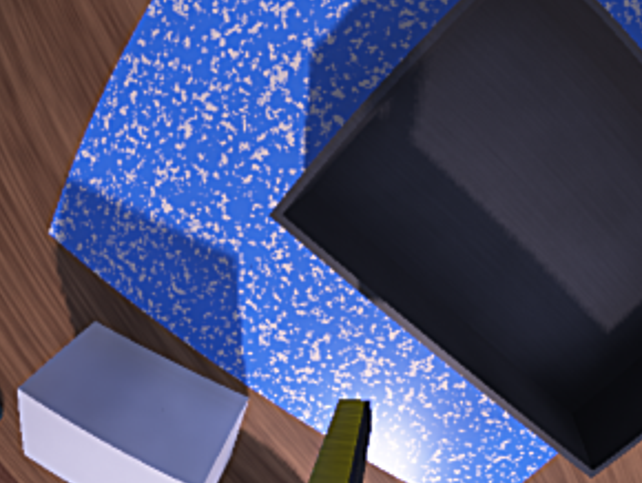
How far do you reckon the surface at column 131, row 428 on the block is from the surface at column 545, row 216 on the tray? 0.19 meters
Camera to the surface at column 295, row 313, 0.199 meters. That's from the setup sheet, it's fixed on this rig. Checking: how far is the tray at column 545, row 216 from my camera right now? 0.163 meters
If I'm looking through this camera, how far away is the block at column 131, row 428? 0.177 meters
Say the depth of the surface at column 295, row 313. 0.199 meters
